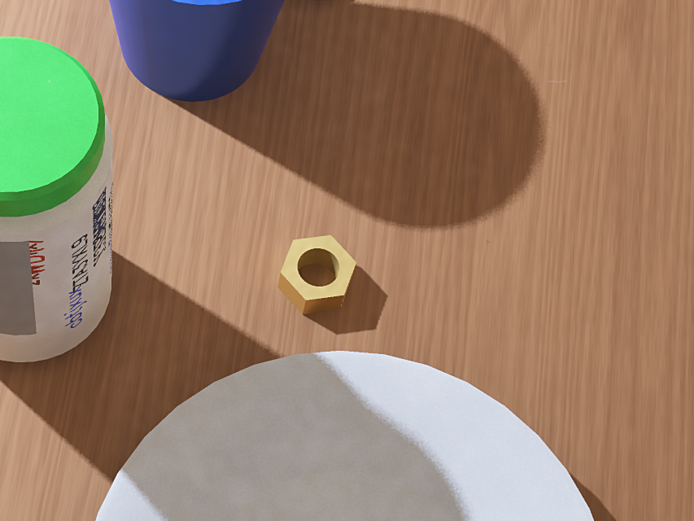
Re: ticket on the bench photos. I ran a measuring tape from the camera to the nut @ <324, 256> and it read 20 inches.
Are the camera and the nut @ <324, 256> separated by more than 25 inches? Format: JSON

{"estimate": false}

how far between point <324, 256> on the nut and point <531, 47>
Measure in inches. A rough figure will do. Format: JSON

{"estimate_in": 4}

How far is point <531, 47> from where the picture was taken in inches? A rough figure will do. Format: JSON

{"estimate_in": 22}

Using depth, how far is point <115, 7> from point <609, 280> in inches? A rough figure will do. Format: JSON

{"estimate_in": 6}

